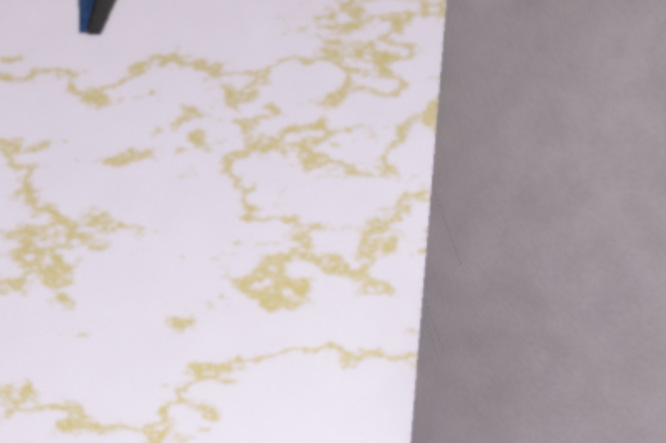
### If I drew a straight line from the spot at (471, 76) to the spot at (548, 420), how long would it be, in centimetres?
4.1

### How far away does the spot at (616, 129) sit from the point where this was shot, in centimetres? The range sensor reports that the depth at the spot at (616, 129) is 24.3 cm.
24.3

